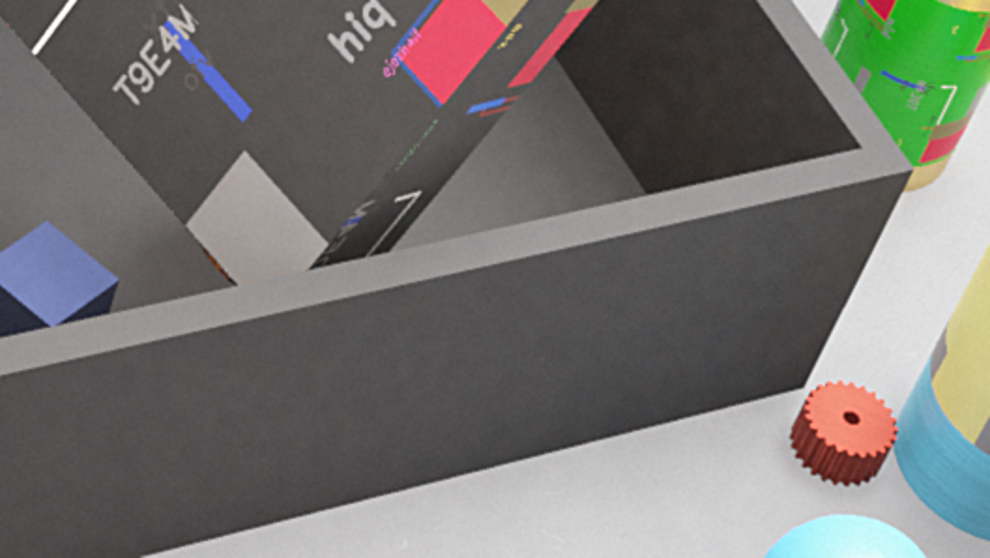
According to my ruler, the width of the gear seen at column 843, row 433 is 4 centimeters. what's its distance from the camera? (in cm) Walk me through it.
Actual size ≈ 4.0 cm, as given
Opposite edges: (799, 411), (886, 455)
Size in pixels = sqrt((886 - 799)^2 + (455 - 411)^2) = 97 px
Focal length ≈ 3800 px
Distance from the camera = focal length * actual size / size in pixels = 3800 * 4.0 / 97 = 156.7 cm
